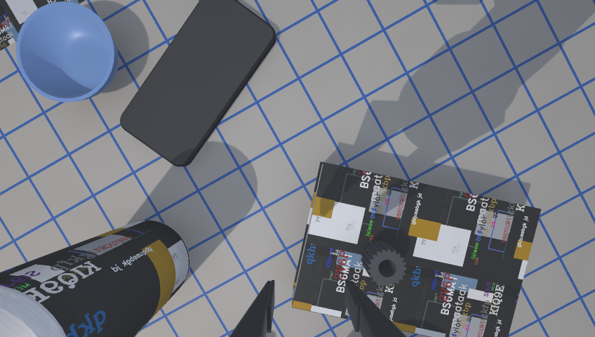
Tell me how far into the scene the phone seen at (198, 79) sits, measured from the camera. About 0.185 metres.
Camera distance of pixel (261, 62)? About 0.19 metres from the camera.
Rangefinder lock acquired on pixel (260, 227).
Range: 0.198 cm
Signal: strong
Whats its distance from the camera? About 0.198 metres, going by the photo. Is 0.198 cm a typo?
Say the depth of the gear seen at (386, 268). 0.164 metres or so.
